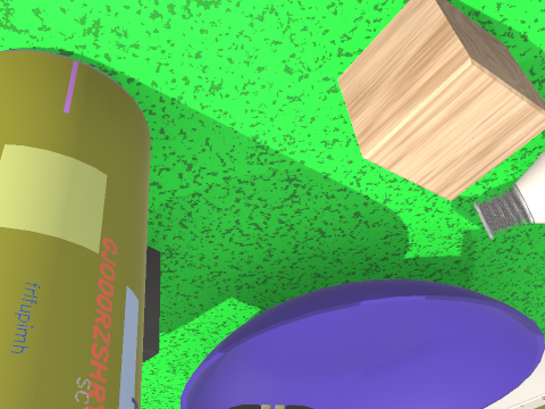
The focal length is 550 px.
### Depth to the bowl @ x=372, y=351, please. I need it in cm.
32.8 cm.

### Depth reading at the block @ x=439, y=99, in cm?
14.1 cm.

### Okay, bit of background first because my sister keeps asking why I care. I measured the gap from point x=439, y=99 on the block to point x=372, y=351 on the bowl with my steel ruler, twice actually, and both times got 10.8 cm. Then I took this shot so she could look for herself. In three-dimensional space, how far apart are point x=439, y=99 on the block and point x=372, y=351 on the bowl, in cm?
10.8 cm.

